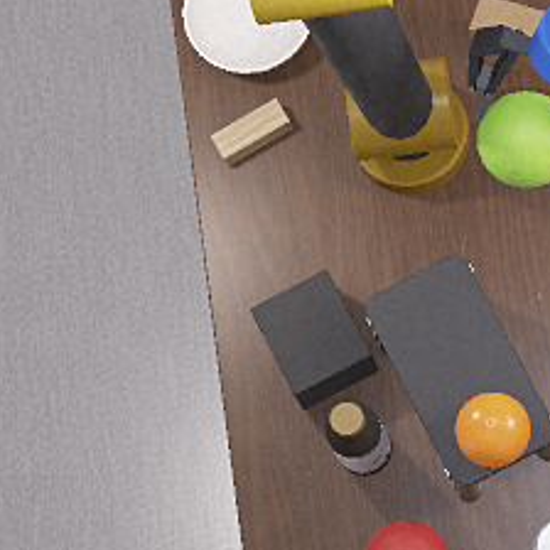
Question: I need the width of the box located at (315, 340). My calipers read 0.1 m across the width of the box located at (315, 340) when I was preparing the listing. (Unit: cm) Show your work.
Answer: Physical size = 10.0 cm (as stated)
Answer: 10.0 cm
